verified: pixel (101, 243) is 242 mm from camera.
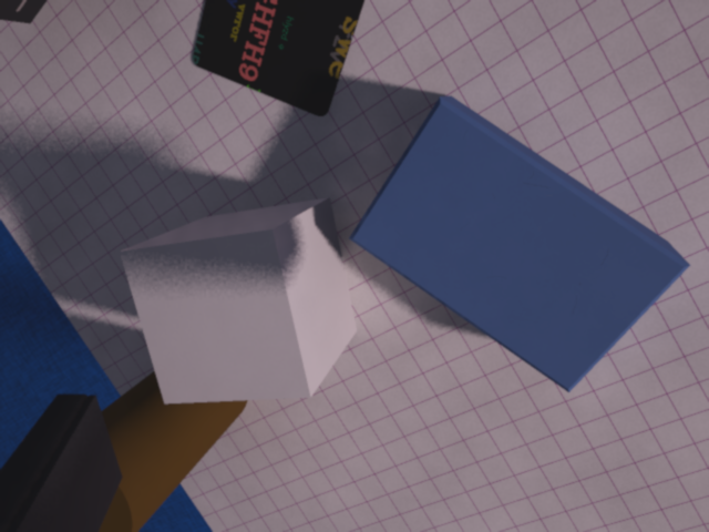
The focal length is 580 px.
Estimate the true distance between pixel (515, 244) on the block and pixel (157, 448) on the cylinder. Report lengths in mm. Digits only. 129
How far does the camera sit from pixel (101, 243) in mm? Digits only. 242
